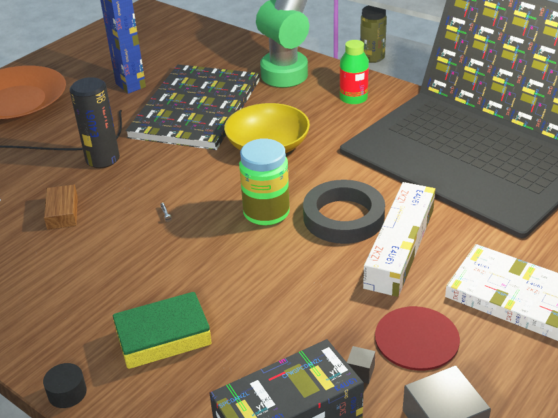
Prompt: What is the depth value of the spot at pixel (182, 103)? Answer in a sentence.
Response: The z-distance from the camera to the spot at pixel (182, 103) is 1.385m.

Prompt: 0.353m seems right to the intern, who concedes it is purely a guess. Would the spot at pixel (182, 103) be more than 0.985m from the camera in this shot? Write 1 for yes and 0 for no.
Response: 1

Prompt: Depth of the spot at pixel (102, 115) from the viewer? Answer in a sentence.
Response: Measured from the camera, the spot at pixel (102, 115) is 1.215m away.

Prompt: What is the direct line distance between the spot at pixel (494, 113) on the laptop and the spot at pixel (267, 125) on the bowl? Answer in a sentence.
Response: Measured point to point, the spot at pixel (494, 113) on the laptop and the spot at pixel (267, 125) on the bowl are 0.361m apart.

